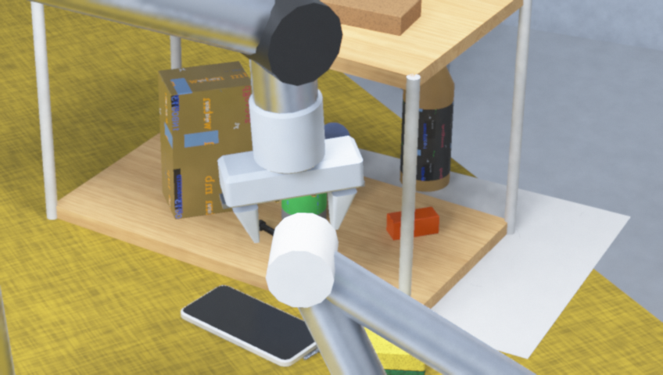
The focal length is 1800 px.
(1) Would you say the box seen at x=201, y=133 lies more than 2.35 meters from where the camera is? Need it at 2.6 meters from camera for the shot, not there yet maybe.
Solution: no
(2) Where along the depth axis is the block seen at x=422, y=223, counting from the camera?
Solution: 2.04 meters
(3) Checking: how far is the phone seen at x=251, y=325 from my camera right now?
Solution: 1.9 meters
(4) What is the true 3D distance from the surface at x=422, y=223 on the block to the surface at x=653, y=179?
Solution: 1.96 meters
